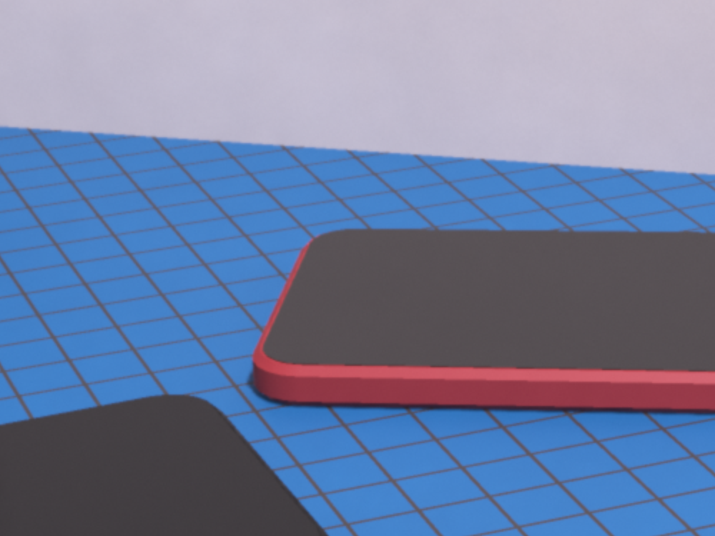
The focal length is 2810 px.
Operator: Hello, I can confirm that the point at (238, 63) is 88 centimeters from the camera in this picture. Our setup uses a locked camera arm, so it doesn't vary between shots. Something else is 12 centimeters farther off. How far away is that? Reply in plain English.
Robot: That comes to 100 centimeters.
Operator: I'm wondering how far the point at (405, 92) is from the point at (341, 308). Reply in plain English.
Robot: It comes to 16 centimeters.
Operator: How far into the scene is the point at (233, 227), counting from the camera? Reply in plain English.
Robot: The camera is 82 centimeters from the point at (233, 227).
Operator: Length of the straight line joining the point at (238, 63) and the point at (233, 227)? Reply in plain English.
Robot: 8 centimeters
